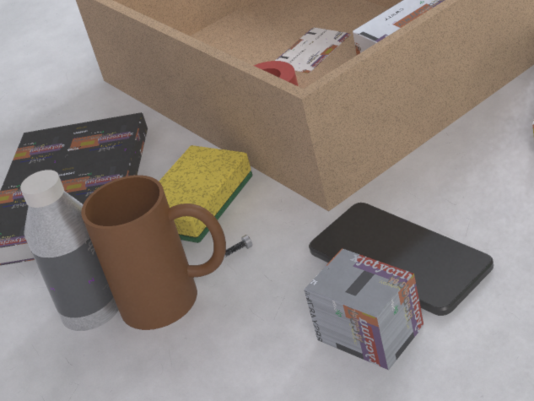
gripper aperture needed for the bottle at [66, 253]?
around 45 mm
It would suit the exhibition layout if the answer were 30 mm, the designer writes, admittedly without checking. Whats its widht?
around 45 mm
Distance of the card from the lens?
around 1166 mm
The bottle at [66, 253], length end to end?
around 139 mm
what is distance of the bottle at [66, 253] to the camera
around 808 mm
